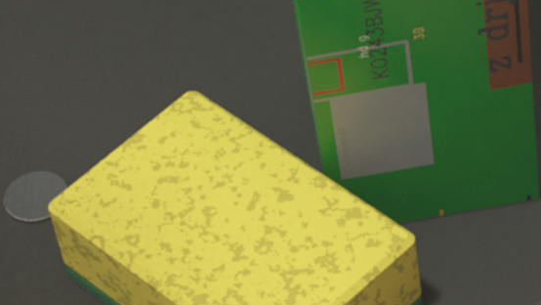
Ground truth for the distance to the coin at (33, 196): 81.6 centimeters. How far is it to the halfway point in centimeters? That would be 40.8 centimeters.
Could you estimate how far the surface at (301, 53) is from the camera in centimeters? The depth is 84.8 centimeters.
